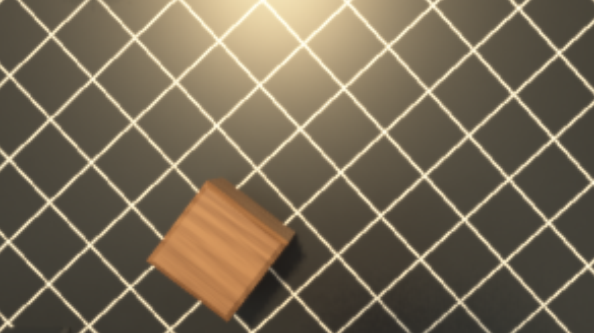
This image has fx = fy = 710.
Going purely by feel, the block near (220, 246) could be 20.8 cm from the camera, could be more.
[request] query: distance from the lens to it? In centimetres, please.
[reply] 17.4 cm.
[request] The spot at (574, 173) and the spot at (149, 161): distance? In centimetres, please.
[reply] 11.8 cm.
